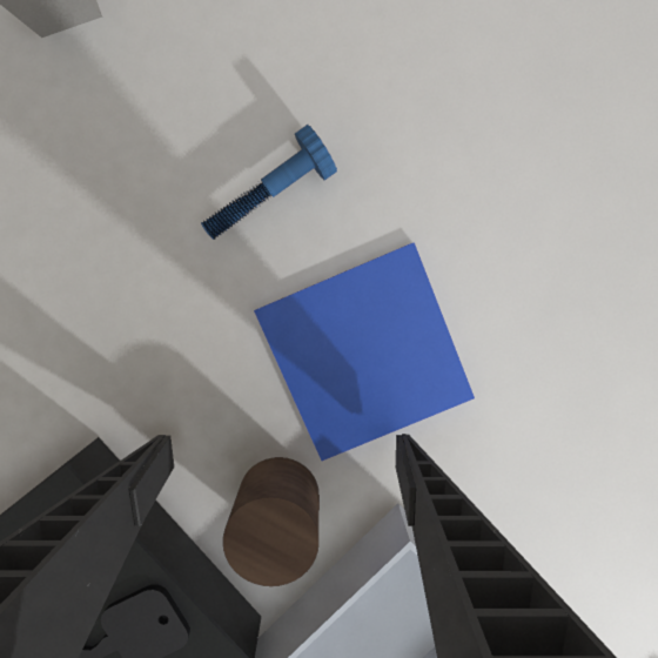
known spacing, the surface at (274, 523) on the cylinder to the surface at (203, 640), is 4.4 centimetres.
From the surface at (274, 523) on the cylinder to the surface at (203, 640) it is 4.4 centimetres.
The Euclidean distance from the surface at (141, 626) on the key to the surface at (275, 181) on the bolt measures 12.4 centimetres.
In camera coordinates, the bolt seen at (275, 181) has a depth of 11.8 centimetres.
